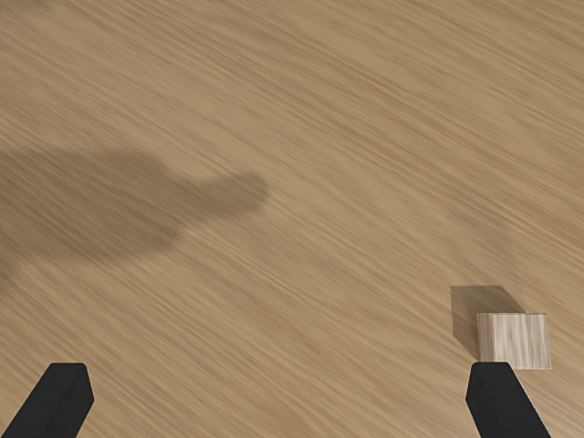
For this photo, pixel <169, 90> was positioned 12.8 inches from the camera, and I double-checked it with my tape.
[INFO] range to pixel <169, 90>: 12.8 inches.
